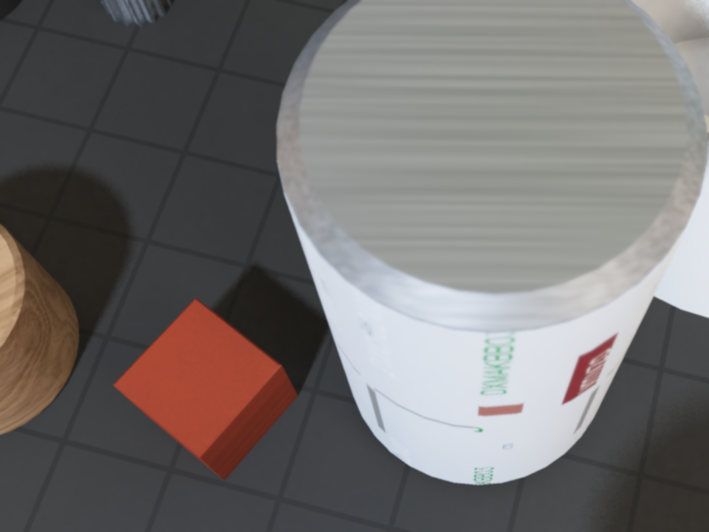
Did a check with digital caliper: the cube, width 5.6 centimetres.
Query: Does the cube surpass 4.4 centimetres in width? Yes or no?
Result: yes
